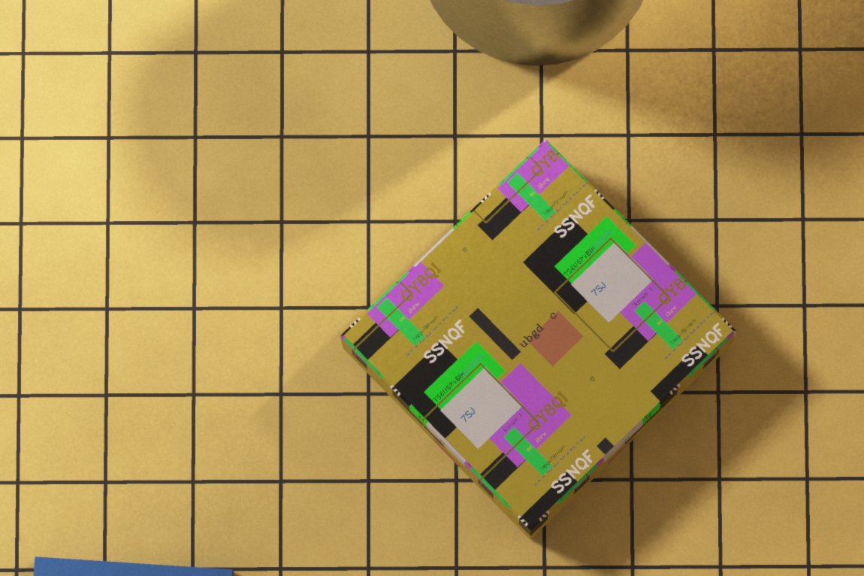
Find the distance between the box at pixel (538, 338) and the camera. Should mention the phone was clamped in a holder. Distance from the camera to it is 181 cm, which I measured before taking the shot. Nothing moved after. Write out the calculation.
Distance ≈ 181.0 cm, as given
So the depth is 181.0 cm.
